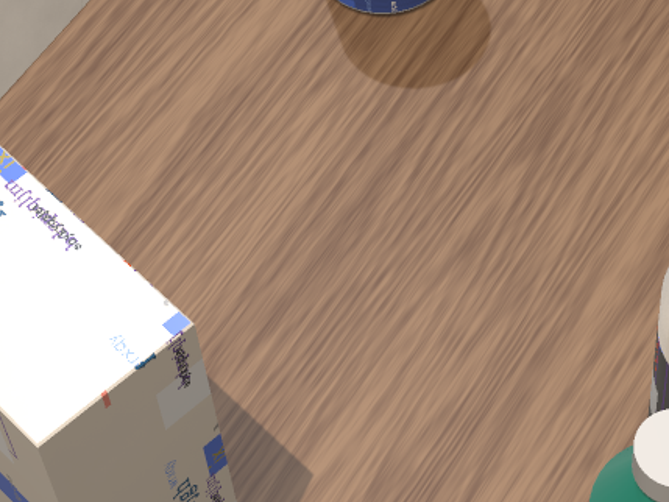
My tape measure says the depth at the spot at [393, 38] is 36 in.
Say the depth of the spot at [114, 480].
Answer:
Approximately 25.4 in
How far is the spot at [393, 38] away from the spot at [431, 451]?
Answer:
Approximately 8.1 in
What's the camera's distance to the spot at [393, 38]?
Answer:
36 in
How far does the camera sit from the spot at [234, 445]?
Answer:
Approximately 31.7 in
